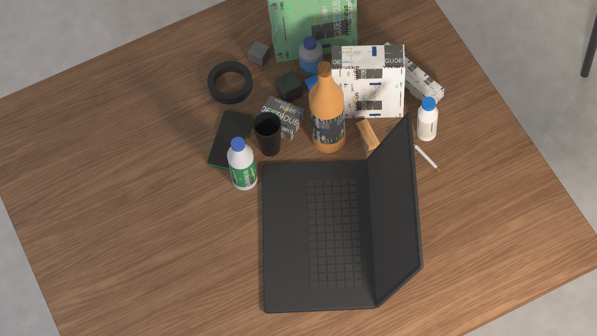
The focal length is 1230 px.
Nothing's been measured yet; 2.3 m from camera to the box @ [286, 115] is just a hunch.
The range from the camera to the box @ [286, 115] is 2.82 m.
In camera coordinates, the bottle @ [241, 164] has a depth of 2.66 m.
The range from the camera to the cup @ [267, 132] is 2.8 m.
